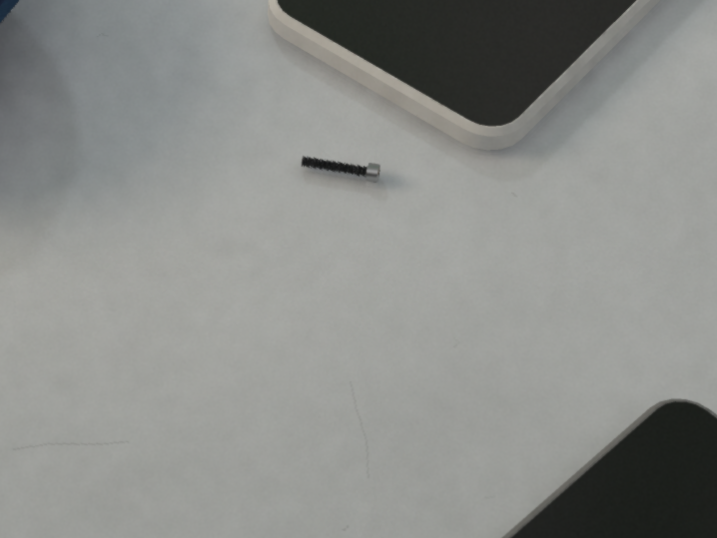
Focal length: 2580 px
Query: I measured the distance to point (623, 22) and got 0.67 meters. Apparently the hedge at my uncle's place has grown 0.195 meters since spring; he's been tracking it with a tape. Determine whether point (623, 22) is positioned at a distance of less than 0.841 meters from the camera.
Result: Yes
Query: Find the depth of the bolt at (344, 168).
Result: 0.635 meters
